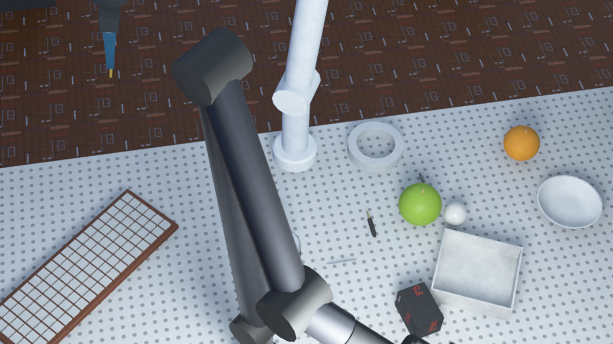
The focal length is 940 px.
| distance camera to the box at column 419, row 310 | 159 centimetres |
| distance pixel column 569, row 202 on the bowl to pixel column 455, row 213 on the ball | 24 centimetres |
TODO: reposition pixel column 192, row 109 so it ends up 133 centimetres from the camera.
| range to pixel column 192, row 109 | 313 centimetres |
